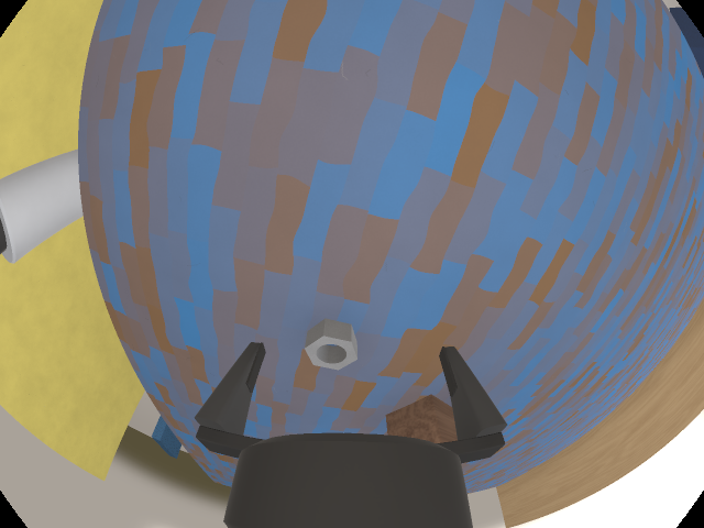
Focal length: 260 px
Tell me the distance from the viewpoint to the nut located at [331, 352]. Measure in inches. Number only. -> 5.7
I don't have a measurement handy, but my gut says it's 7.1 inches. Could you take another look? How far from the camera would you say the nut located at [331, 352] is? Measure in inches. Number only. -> 5.7
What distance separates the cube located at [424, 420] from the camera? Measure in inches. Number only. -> 6.6
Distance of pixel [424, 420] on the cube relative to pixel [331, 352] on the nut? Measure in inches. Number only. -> 3.9
